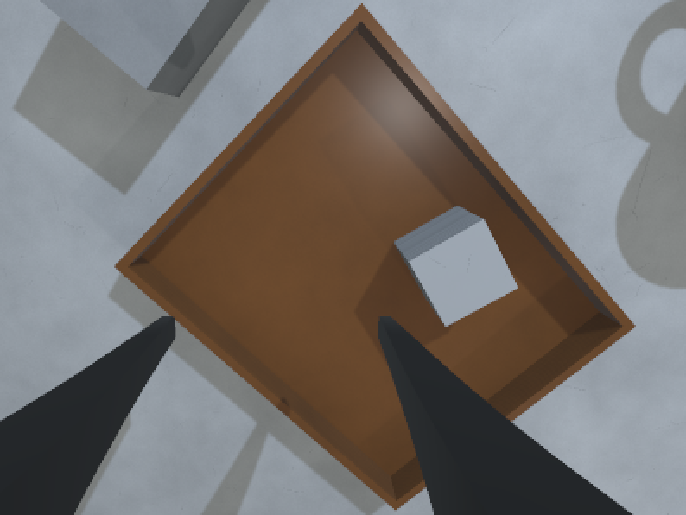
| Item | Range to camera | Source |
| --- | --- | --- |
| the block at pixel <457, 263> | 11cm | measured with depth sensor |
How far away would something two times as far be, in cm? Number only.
22
